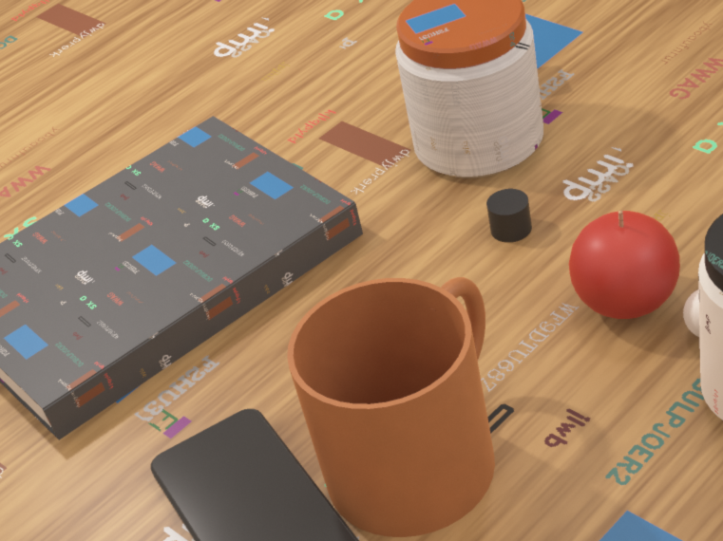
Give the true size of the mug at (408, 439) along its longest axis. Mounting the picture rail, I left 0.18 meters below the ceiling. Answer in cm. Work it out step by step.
Distance from the camera ~ 69.7 cm
Endpoints: (382, 279), (399, 536)
Size in pixels = sqrt((399 - 382)**2 + (536 - 279)**2) = 258 px
Focal length ~ 1370 px
Actual size = distance from the camera * size in pixels / focal length = 69.7 * 258 / 1370 = 13.1 cm
